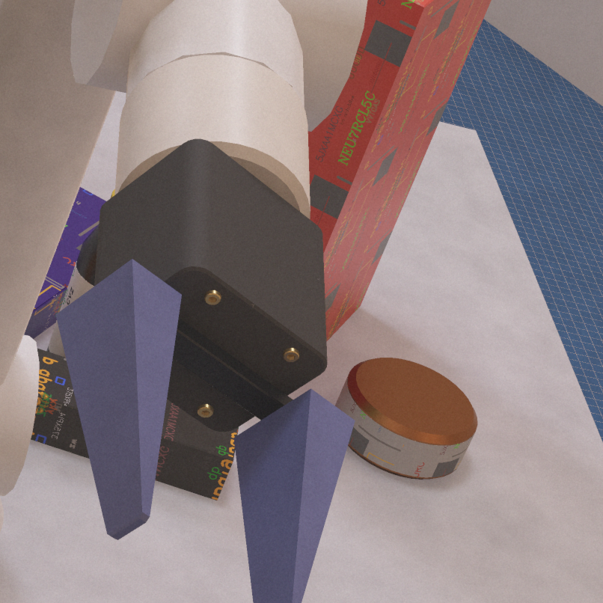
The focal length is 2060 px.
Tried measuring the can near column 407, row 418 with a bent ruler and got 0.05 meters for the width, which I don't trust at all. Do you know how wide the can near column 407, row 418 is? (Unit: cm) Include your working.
Depth ≈ 125.5 cm
Endpoints: (342, 388), (467, 448)
Span in the image = √((467 − 342)² + (448 − 388)²) = 139 px
Physical span = depth × span in the image ÷ focal length = 125.5 × 139 ÷ 2060 = 8.5 cm
